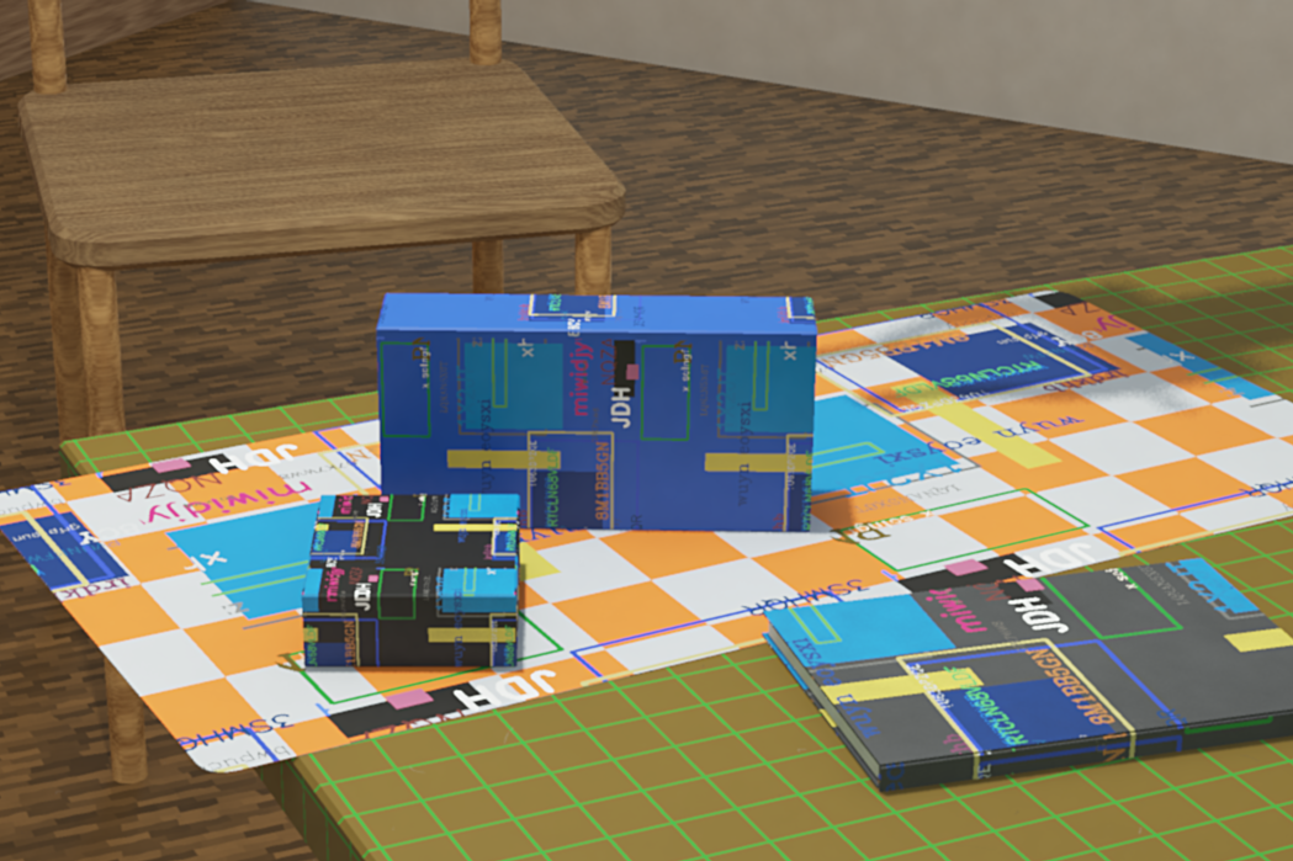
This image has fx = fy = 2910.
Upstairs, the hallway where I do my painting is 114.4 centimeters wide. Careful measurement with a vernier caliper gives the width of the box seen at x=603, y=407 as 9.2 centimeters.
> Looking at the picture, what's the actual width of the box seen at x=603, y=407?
9.2 centimeters wide.
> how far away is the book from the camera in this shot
It's 101.6 centimeters away.
